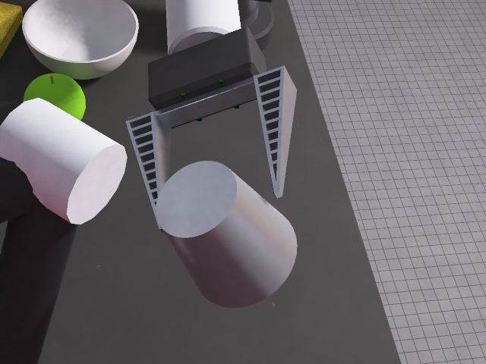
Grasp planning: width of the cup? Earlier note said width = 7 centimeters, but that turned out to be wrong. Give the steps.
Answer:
Distance from the camera ≈ 52.8 cm
Edges: (186, 270), (261, 196)
Span in pixels = √((261 − 186)² + (270 − 196)²) = 105 px
Focal length ≈ 750 px
Physical span = distance from the camera × span in pixels / focal length = 52.8 × 105 / 750 = 7.4 cm
